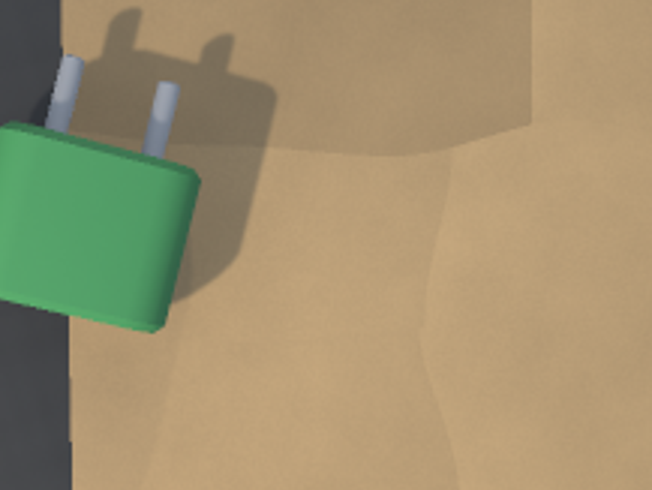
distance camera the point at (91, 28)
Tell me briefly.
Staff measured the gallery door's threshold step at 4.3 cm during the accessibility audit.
Close to 22 cm.
